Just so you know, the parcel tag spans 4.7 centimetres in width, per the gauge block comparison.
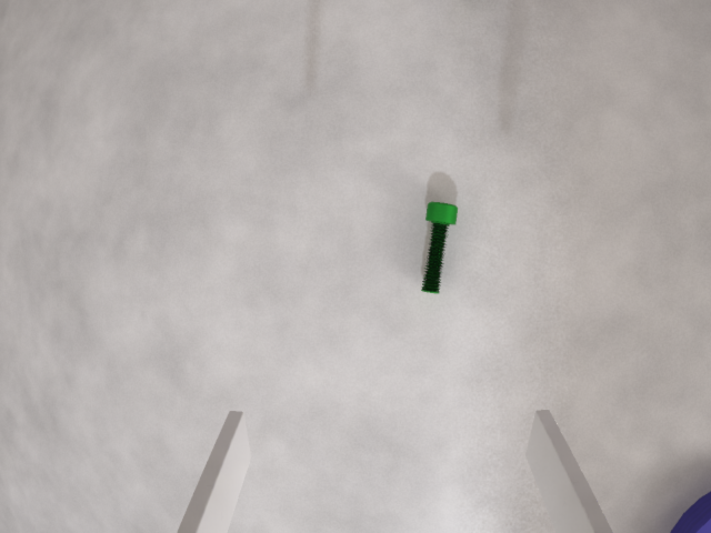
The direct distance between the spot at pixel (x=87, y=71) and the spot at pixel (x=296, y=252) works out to 18.6 centimetres.
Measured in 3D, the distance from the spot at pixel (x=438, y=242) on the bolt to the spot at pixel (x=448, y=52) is 8.5 centimetres.
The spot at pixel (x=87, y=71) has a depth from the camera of 24.2 centimetres.
